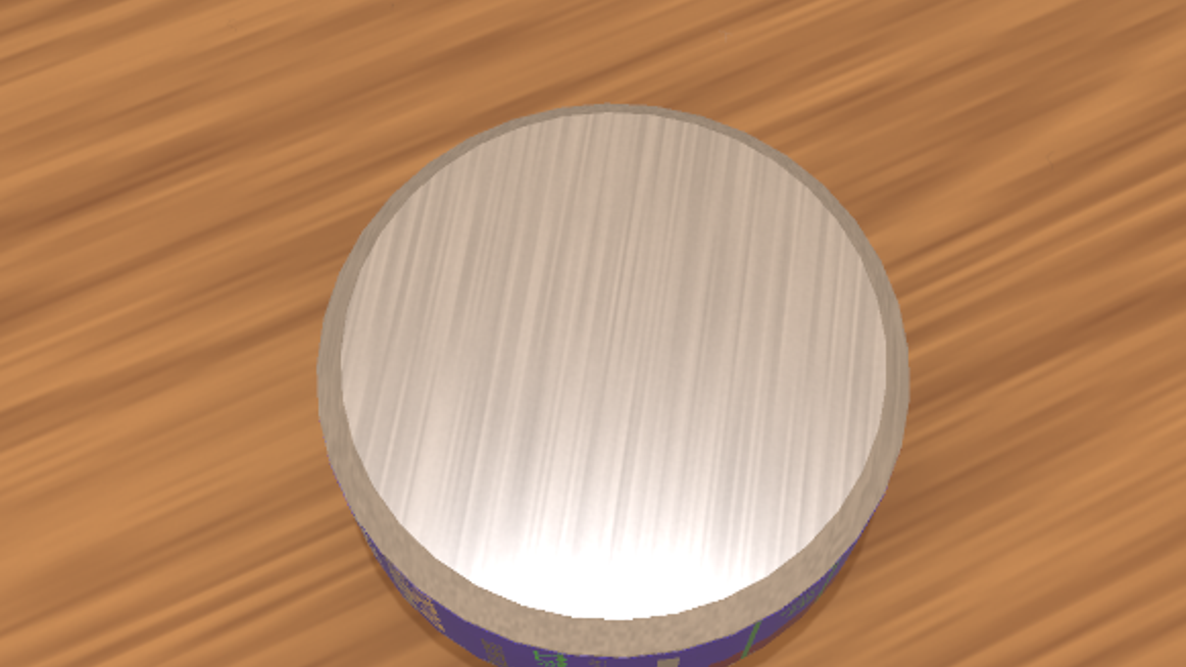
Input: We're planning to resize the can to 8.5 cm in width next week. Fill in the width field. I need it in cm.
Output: It measures about 8.3 cm.
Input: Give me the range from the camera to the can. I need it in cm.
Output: I'd say 21.5 cm.
